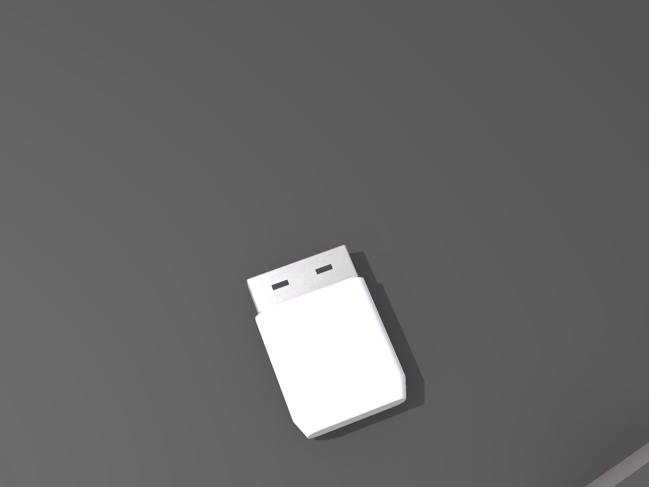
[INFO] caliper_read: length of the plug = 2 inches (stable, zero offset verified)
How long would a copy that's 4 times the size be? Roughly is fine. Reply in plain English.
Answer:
Going by the figure you gave, it's 8 inches.
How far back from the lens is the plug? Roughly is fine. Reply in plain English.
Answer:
10 inches from the camera.
